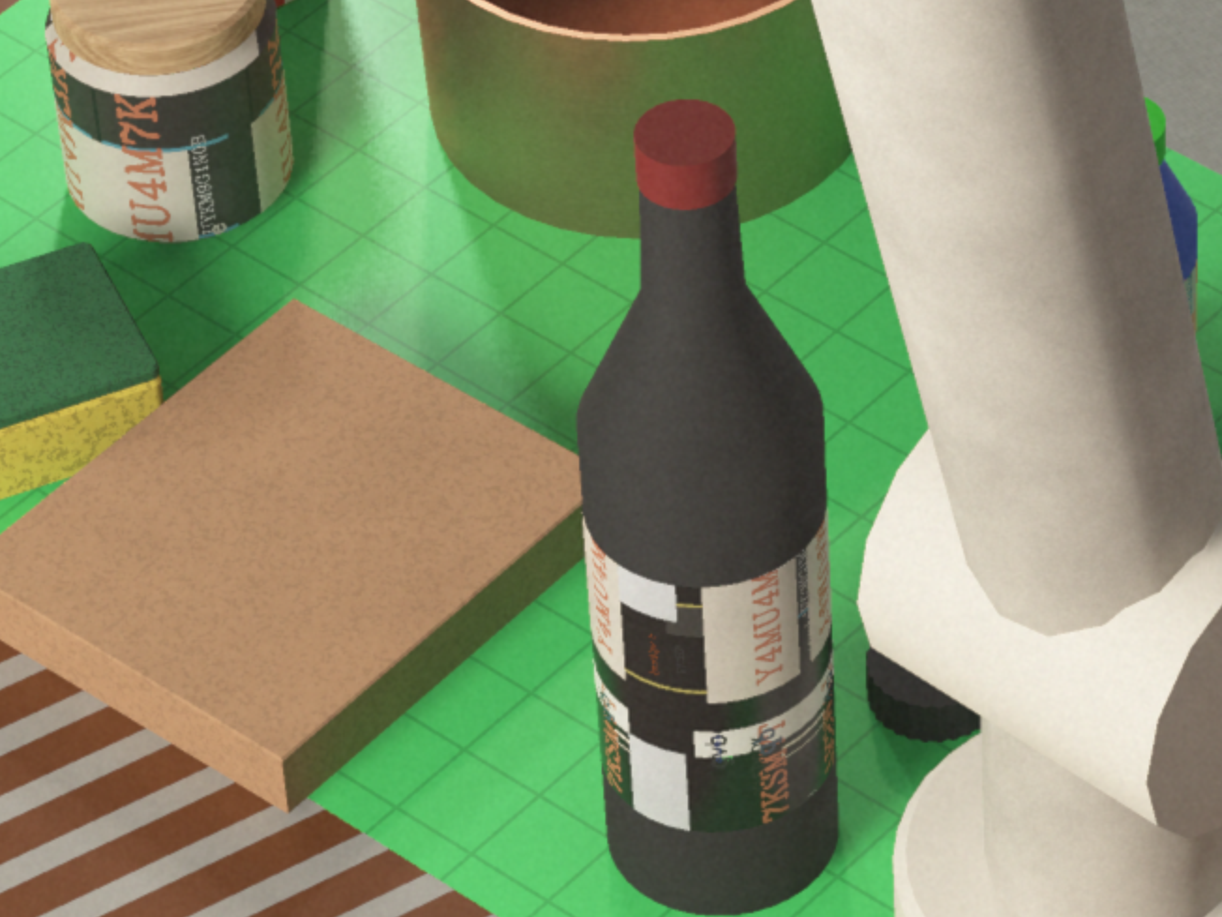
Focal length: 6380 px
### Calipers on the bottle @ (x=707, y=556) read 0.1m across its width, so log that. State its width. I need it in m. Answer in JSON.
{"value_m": 0.1}

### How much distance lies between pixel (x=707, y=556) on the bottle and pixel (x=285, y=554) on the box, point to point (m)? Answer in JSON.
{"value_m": 0.33}

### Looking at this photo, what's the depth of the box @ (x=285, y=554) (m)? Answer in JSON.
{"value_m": 2.87}

